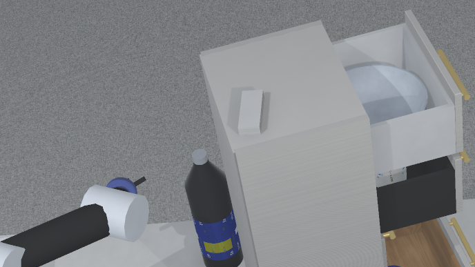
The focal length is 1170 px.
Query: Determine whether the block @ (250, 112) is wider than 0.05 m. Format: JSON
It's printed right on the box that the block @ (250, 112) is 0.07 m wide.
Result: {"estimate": true}
